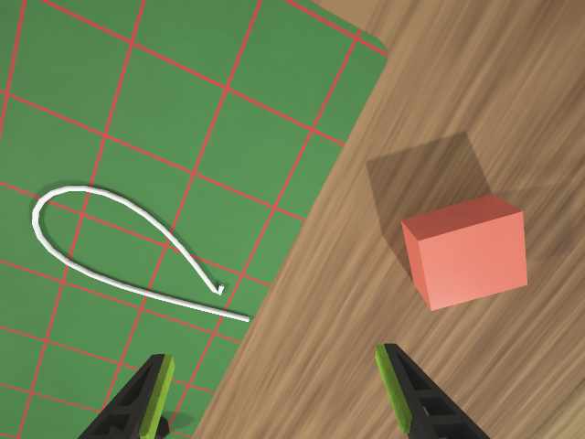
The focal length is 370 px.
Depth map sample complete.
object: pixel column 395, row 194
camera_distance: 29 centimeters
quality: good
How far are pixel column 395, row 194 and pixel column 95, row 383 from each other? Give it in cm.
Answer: 32.2 cm
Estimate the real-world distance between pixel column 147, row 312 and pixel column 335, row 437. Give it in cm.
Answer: I get 23.6 cm.
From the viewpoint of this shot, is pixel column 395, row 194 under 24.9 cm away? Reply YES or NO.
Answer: NO
